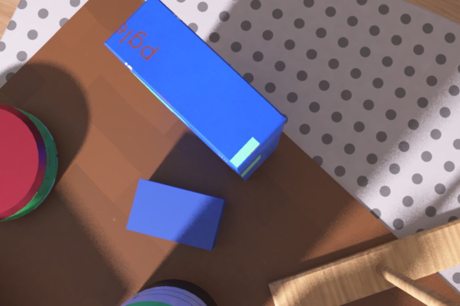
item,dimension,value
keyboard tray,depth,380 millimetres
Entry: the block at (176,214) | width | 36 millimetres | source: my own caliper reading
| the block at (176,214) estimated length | 62 millimetres |
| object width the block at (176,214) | 36 millimetres |
